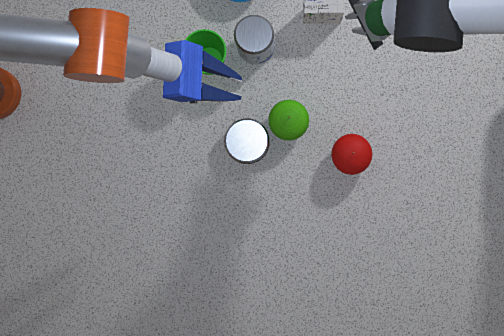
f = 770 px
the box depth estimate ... 1.44 meters.
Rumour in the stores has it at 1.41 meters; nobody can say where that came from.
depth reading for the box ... 1.44 meters.
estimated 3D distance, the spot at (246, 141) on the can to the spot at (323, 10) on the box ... 0.29 meters.
